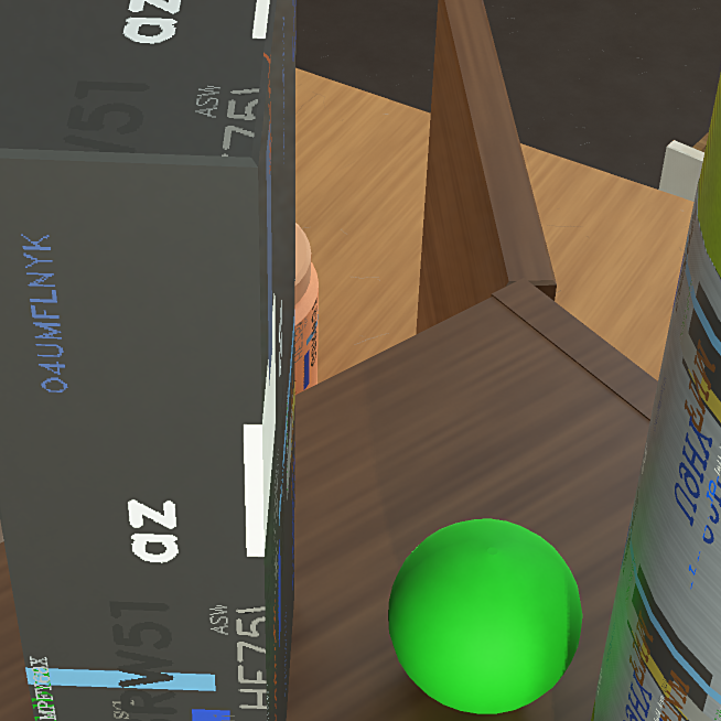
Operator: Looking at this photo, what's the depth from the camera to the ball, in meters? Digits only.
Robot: 0.338
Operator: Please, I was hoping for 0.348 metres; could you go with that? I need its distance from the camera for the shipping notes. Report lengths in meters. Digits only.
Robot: 0.338
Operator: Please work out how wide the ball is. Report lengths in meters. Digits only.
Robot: 0.039
